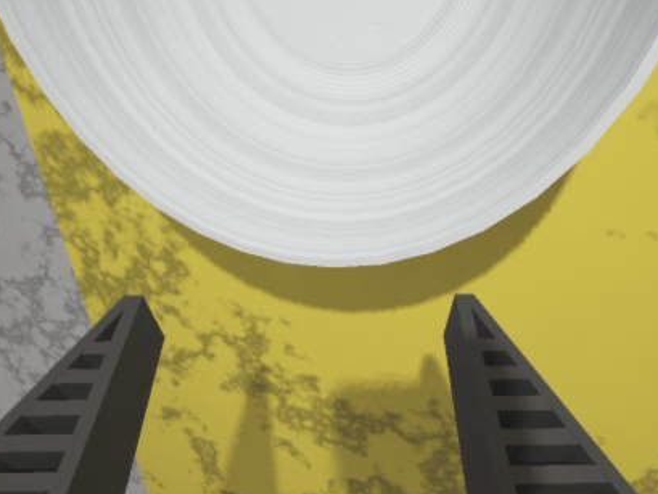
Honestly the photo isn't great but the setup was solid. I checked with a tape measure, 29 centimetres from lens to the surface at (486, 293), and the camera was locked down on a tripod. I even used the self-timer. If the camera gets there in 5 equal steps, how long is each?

5.8 centimetres

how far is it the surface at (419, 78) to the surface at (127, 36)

about 14.4 centimetres

